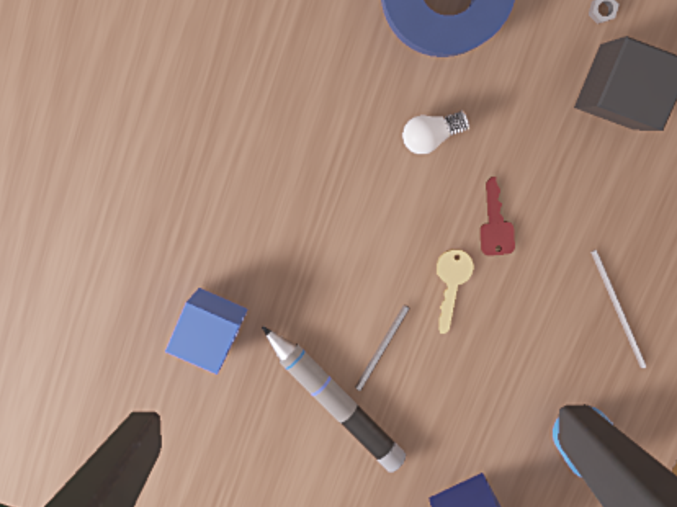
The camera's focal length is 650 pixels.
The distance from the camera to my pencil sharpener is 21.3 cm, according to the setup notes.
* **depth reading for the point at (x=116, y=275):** 39.9 cm
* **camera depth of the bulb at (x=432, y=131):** 35.9 cm
